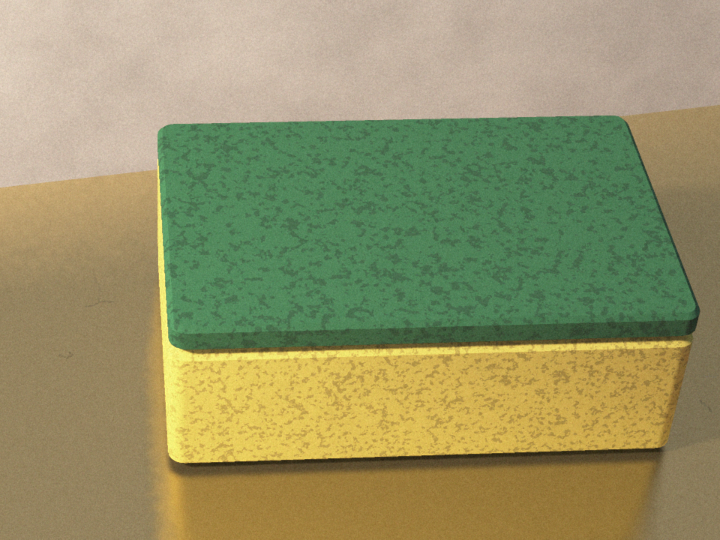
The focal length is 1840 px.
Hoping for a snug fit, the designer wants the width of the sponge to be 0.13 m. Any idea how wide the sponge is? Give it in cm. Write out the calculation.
Depth ~ 35.2 cm
Edge pixels: (160, 294), (687, 277)
Span in pixels = sqrt((687 - 160)**2 + (294 - 277)**2) = 527 px
True span = depth * span in pixels / focal length = 35.2 * 527 / 1840 = 10.1 cm
